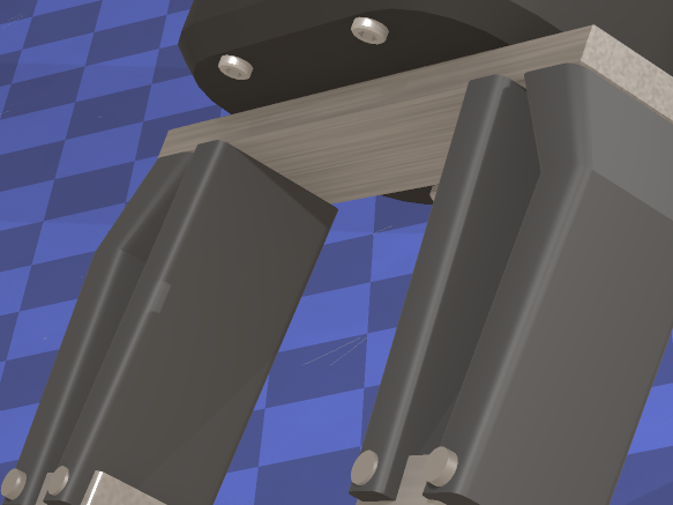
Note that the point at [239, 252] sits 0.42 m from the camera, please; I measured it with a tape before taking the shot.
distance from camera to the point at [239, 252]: 0.42 m
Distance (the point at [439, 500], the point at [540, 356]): 0.021 m
